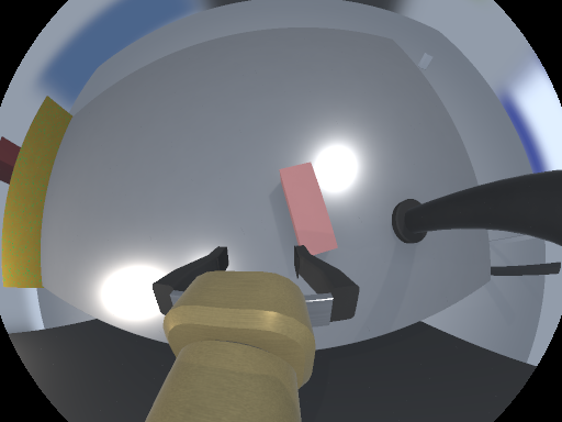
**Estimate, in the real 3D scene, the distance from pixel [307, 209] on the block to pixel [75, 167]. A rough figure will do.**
0.93 m

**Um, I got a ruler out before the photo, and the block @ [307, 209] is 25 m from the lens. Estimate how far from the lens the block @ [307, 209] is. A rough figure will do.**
About 0.28 m, going by the photo. Is 25 m a typo?

